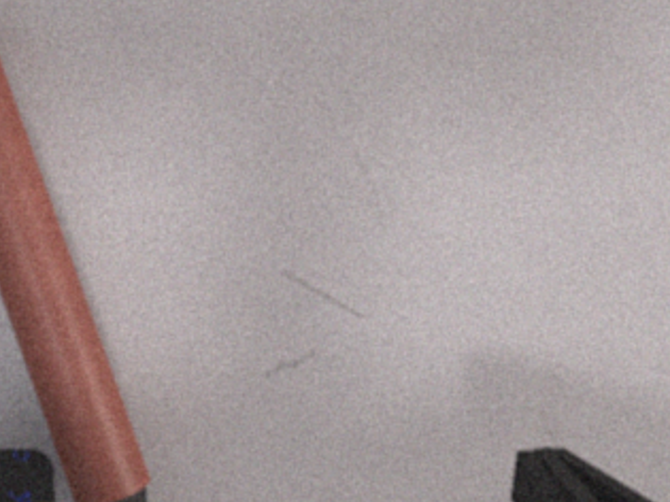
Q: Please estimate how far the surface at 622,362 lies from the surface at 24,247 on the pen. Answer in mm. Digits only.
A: 81
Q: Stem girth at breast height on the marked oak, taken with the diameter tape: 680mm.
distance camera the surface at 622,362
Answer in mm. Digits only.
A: 173
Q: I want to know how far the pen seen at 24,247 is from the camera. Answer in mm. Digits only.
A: 152
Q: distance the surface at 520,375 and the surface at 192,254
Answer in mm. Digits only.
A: 47
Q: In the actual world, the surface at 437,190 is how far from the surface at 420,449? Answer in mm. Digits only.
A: 35
